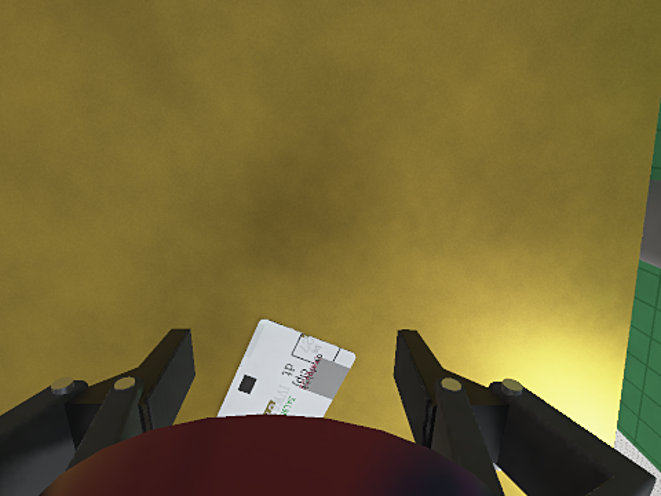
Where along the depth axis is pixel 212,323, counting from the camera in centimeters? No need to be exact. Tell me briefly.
The depth of pixel 212,323 is 18 centimeters.
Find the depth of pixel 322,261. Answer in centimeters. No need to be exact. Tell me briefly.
Along the camera's viewing axis, pixel 322,261 is 17 centimeters out.
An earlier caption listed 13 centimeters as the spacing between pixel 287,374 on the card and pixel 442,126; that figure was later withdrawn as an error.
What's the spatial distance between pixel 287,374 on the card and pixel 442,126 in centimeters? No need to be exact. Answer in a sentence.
As the crow flies, pixel 287,374 on the card to pixel 442,126 is 14 centimeters.
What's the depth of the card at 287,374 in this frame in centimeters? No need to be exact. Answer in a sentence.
The card at 287,374 has a depth from the camera of 19 centimeters.
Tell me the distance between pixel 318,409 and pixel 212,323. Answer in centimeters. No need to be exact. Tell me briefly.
The Euclidean distance from pixel 318,409 to pixel 212,323 measures 8 centimeters.
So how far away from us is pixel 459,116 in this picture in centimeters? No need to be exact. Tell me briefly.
The depth at pixel 459,116 is 16 centimeters.
